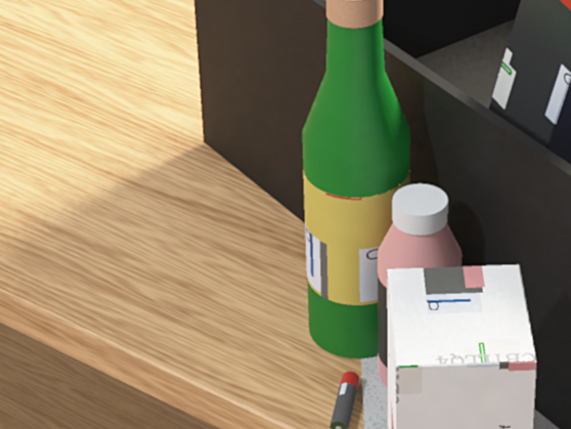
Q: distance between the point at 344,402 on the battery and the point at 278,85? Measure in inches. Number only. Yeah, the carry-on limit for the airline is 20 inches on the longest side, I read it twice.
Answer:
8.8
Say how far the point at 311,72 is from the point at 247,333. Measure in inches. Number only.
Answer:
6.3
